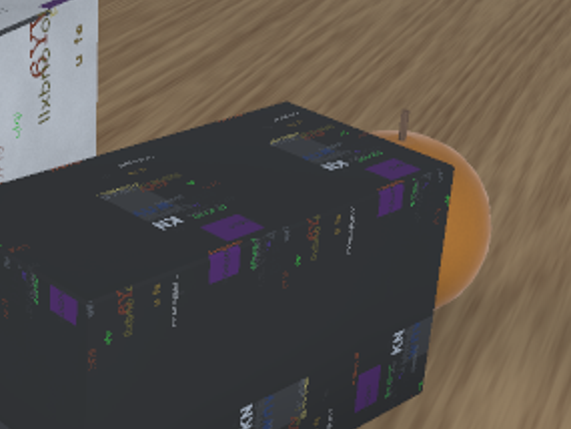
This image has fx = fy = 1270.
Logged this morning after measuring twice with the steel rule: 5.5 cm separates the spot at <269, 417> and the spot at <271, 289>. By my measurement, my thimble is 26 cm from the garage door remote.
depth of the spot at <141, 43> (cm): 96.2
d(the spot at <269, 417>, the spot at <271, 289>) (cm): 5.5
